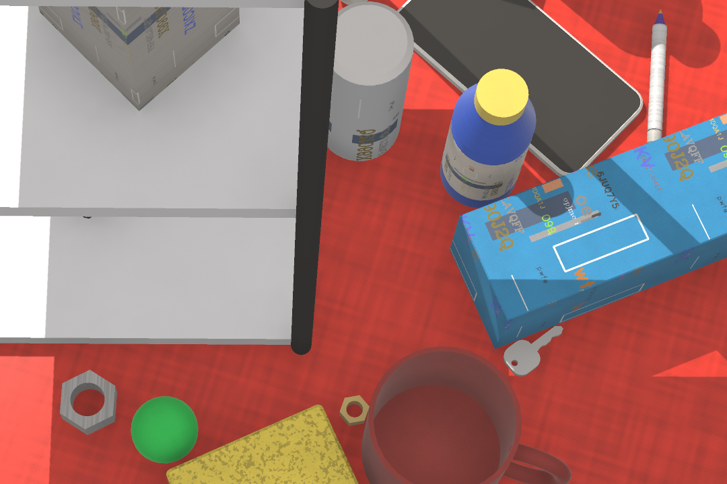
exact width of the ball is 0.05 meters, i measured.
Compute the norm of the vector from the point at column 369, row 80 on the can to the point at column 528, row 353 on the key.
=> approximately 0.267 meters
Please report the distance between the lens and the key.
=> approximately 1.522 meters
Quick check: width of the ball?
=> 0.05 meters
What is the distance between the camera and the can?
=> approximately 1.414 meters
